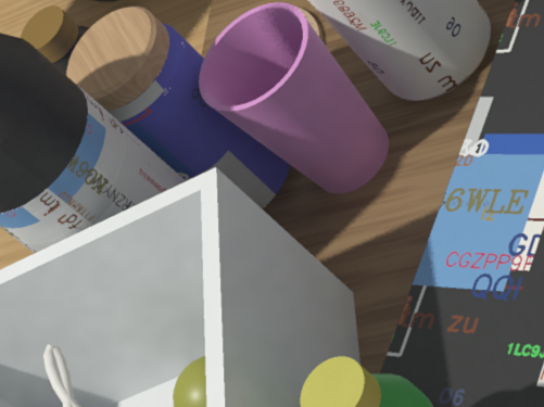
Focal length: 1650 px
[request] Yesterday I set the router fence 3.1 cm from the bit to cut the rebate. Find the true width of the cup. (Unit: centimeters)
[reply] 5.7cm
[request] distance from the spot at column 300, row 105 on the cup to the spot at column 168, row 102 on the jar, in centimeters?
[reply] 6.8cm
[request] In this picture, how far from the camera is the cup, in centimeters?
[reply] 81cm
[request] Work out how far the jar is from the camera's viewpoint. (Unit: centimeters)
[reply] 82.8cm
